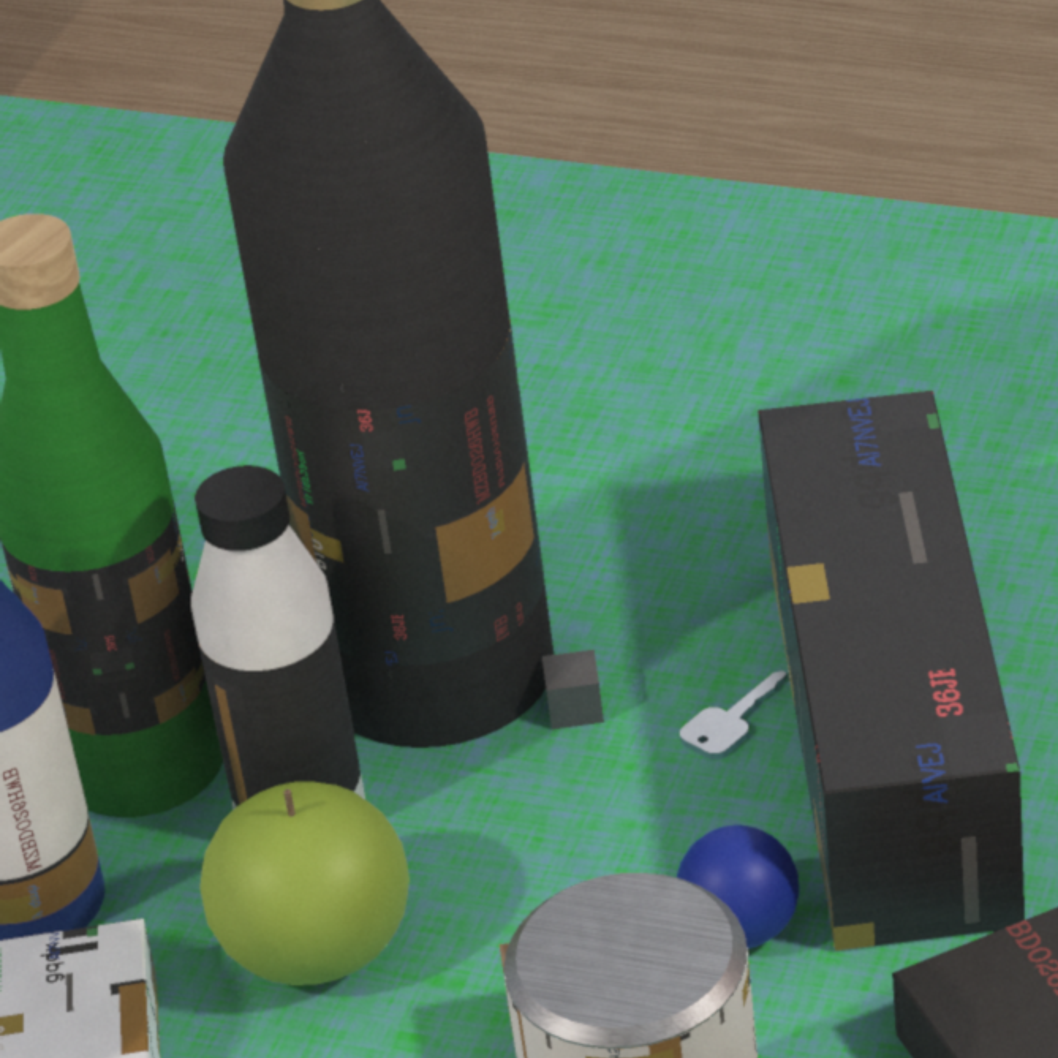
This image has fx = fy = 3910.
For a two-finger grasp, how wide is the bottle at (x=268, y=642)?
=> 5 centimeters
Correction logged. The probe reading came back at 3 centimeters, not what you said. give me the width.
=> 3 centimeters
